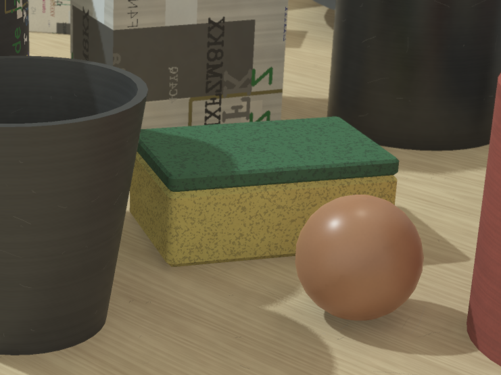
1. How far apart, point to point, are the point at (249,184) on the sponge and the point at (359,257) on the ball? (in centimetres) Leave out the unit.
6.5
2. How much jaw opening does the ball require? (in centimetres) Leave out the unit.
3.9
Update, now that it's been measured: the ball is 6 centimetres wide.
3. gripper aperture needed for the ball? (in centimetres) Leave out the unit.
6
